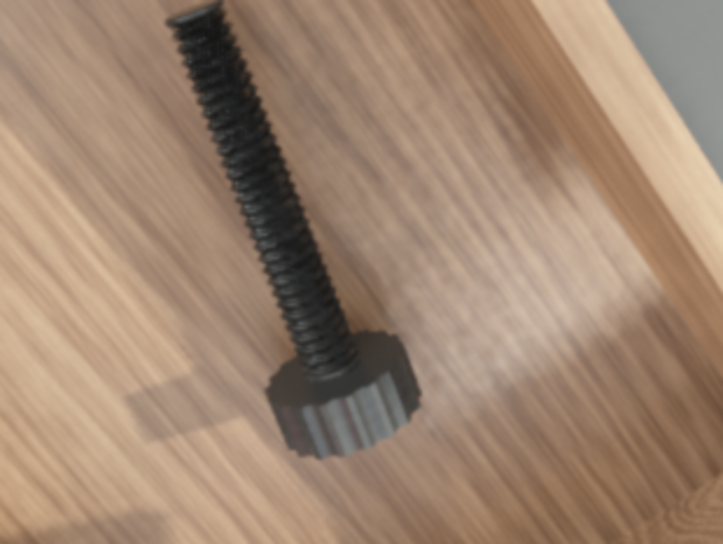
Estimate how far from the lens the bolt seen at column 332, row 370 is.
I'd say 14 cm.
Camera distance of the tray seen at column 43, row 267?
Looks like 14.6 cm.
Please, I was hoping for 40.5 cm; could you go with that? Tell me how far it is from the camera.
Estimated at 14.6 cm.
